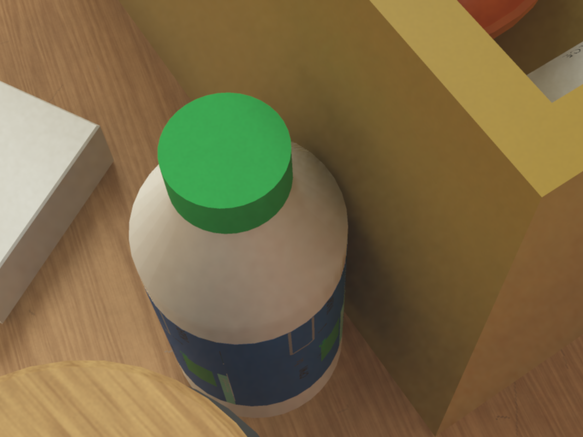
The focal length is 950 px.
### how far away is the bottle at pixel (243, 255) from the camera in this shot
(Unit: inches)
8.8 inches

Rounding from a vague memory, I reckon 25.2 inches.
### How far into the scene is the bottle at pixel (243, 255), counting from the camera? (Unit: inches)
8.8 inches

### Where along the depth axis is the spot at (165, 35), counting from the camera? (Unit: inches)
13.8 inches

